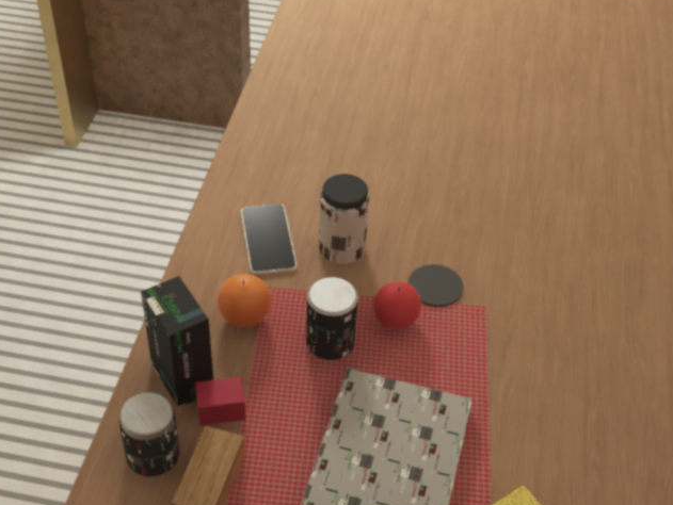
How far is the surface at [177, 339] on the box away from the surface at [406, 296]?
37 centimetres
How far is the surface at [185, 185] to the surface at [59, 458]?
100 centimetres
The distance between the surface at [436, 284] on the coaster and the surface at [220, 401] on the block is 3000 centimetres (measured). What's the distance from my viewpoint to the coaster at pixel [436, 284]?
163 centimetres
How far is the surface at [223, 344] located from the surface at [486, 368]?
40 centimetres
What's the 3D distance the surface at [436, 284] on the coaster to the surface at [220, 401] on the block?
About 42 centimetres, going by the photo. Is 3000 centimetres a typo?
